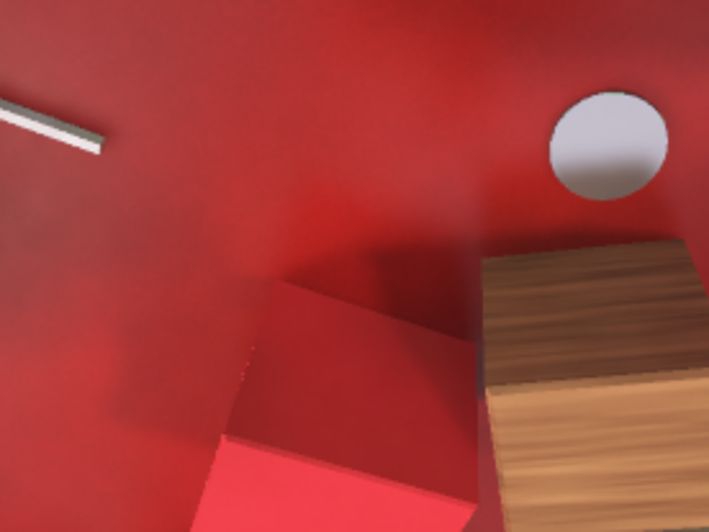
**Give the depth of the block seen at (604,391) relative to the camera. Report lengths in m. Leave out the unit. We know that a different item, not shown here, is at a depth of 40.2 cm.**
0.129

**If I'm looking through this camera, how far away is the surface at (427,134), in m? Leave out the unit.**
0.152

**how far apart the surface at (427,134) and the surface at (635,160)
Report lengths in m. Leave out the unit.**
0.04

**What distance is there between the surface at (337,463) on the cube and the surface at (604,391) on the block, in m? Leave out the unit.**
0.048

